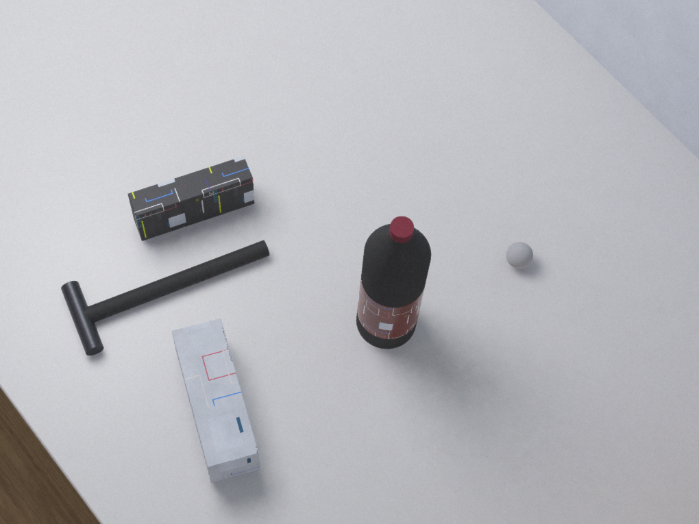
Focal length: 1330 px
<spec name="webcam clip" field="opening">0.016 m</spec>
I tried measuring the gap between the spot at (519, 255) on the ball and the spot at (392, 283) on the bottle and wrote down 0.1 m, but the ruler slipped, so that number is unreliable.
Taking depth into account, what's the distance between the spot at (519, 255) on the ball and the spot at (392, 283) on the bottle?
My estimate is 0.3 m.
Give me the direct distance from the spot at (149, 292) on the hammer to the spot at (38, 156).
Just about 0.3 m.
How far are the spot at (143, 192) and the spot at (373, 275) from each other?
approx 0.4 m
